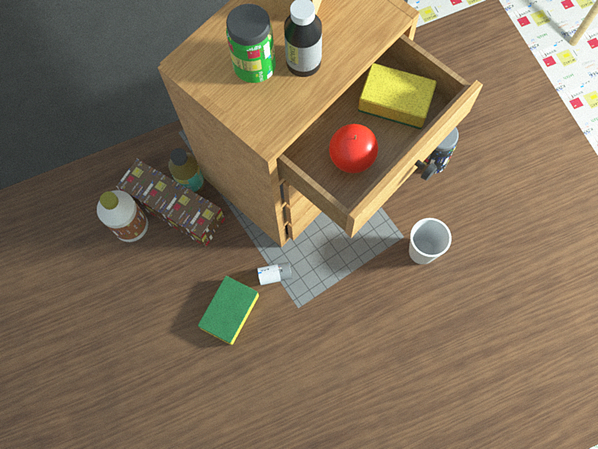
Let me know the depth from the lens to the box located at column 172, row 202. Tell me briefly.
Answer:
Roughly 1209 mm.
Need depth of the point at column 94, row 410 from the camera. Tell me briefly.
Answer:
It's 1159 mm away.
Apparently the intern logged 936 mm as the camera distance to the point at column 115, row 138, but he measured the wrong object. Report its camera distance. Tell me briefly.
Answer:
It's 1931 mm away.
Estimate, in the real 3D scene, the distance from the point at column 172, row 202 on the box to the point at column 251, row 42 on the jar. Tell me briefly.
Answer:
It's about 484 mm.
